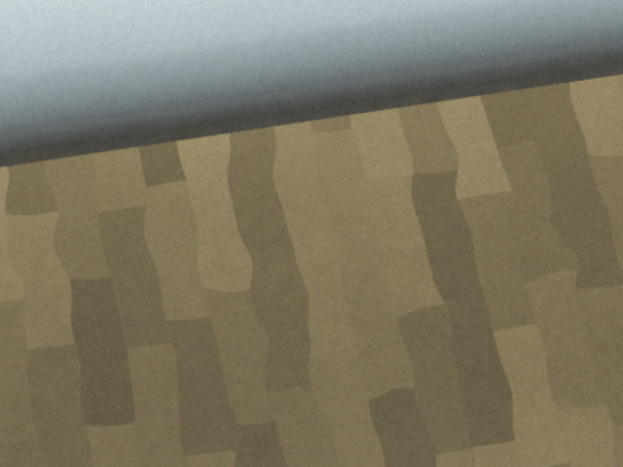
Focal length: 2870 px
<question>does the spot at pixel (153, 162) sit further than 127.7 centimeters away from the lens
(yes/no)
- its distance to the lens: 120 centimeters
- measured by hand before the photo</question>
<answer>no</answer>
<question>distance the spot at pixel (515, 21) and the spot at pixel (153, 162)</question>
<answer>Straight line: 58.4 centimeters.</answer>
